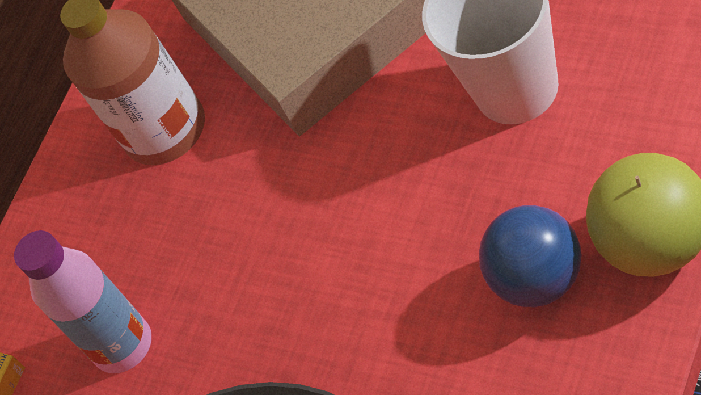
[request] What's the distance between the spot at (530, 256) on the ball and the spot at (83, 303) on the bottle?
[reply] 0.3 m
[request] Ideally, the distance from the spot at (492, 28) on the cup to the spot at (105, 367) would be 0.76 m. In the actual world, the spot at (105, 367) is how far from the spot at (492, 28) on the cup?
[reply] 0.37 m
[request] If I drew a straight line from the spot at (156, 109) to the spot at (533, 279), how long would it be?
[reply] 0.33 m
